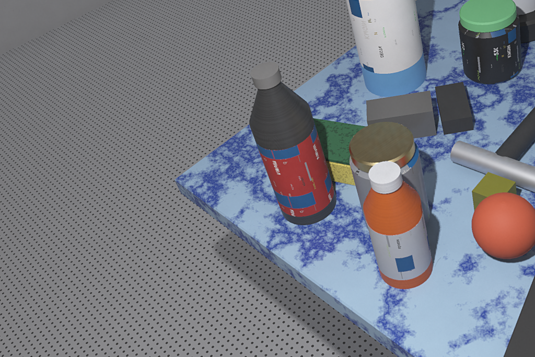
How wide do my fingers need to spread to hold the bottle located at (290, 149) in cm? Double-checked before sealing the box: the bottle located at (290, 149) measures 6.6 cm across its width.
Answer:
6.6 cm.
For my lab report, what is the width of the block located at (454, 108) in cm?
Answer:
3.7 cm.
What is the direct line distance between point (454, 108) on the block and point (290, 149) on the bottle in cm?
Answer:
25 cm.
